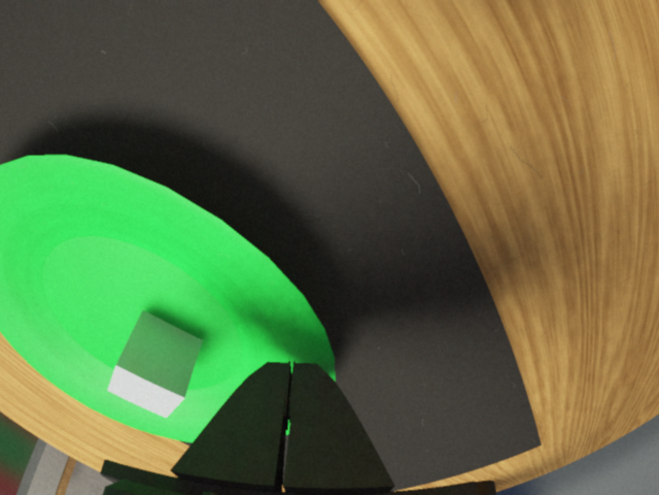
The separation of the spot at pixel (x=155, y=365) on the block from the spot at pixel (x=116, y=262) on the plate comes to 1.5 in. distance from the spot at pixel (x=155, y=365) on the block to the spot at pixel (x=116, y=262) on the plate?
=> 1.5 in
